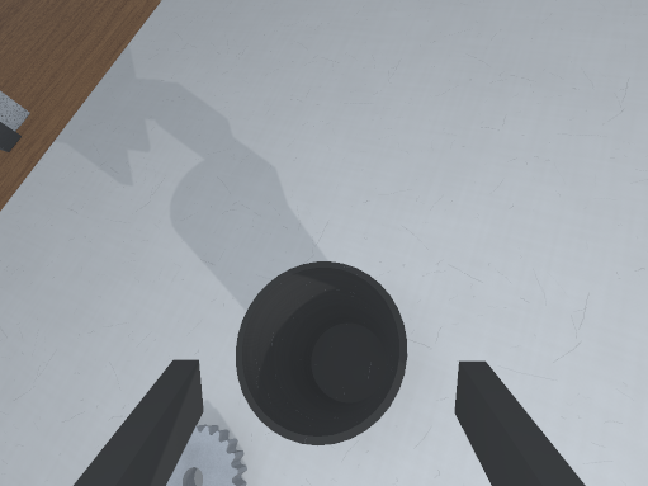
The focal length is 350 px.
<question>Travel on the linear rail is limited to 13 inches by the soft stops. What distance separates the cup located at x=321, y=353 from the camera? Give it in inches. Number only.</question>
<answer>8.5</answer>
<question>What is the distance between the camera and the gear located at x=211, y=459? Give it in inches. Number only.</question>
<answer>7.9</answer>
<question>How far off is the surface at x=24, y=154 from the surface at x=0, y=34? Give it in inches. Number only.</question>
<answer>43.7</answer>
